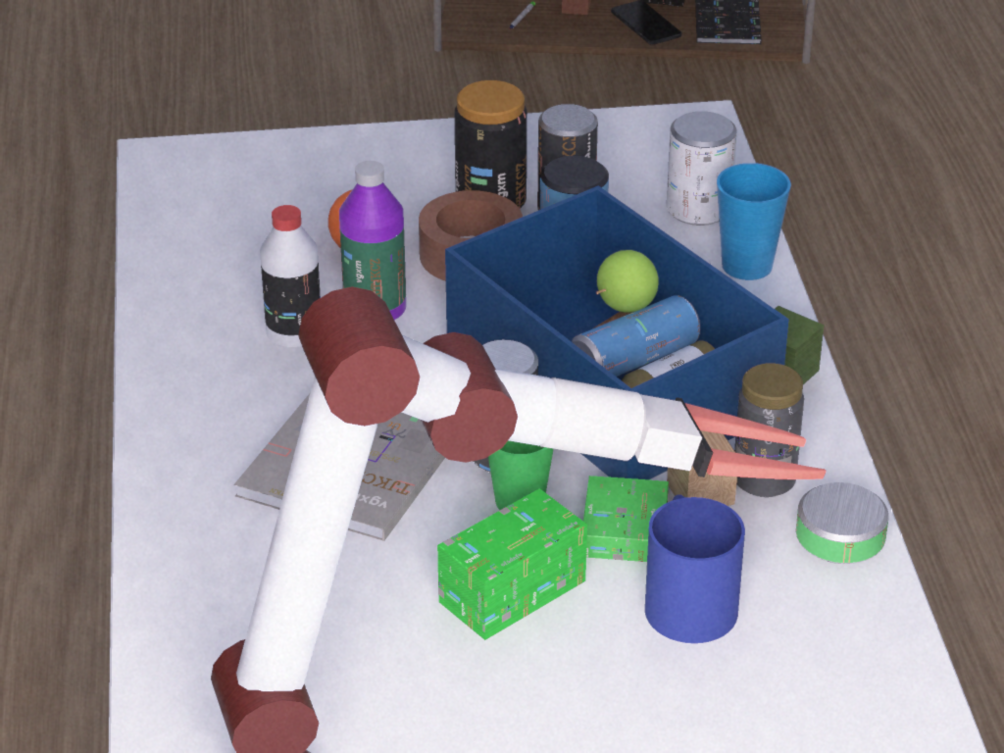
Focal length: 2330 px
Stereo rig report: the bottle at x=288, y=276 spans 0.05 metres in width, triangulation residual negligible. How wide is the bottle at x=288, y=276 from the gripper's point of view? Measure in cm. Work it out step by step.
Real size = 5.0 cm (from the question)
So the width is 5.0 cm.
